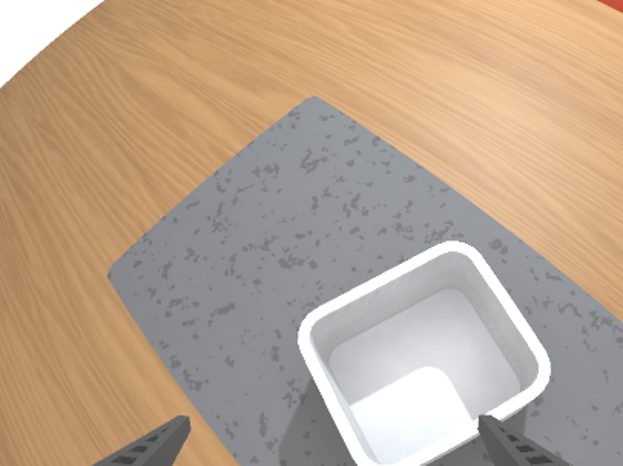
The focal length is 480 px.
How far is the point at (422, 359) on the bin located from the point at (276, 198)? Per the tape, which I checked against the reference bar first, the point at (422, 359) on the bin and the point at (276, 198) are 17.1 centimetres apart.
17.1 centimetres
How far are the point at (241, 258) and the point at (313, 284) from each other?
6.2 centimetres
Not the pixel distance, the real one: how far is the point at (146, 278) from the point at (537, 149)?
33.1 centimetres
